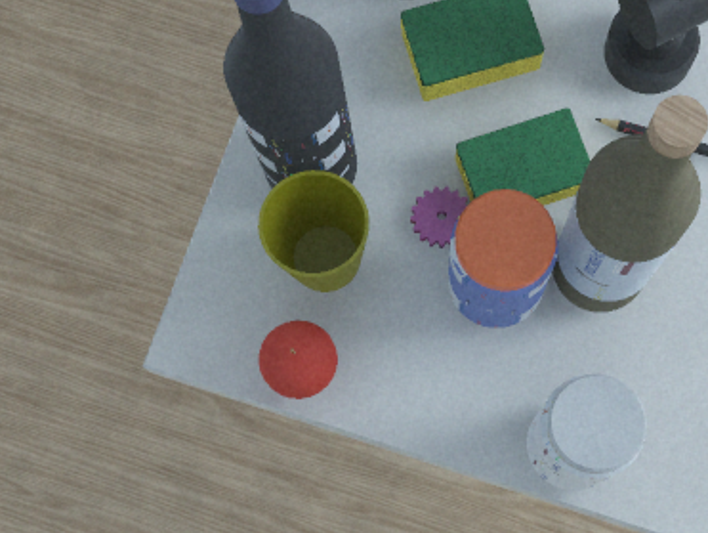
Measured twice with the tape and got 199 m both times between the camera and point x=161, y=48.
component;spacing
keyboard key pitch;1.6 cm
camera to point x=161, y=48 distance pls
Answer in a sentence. I think there's been a mix-up: it looks like 199 cm, not 199 m.
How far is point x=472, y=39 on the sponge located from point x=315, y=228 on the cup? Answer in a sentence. It's about 19.7 cm.
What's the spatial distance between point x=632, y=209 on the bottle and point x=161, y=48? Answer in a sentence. I'd say 144.5 cm.
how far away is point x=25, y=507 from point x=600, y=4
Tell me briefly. Straight line: 127 cm.
